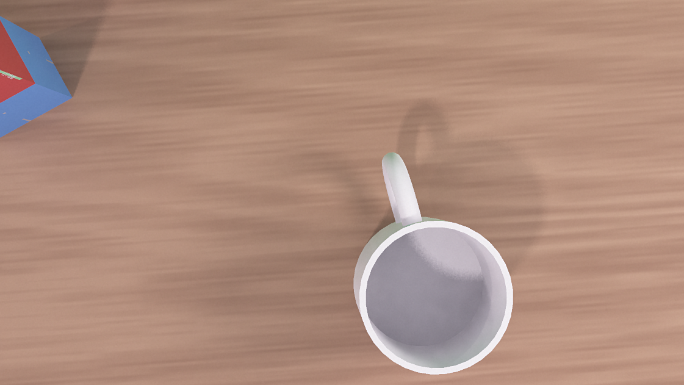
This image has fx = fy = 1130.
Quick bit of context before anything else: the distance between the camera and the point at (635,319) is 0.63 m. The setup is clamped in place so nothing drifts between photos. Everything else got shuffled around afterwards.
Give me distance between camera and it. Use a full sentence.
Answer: The z-distance from the camera to the point at (635,319) is 0.63 m.
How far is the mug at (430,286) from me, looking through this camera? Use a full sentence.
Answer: The camera is separated from the mug at (430,286) by 0.623 m.
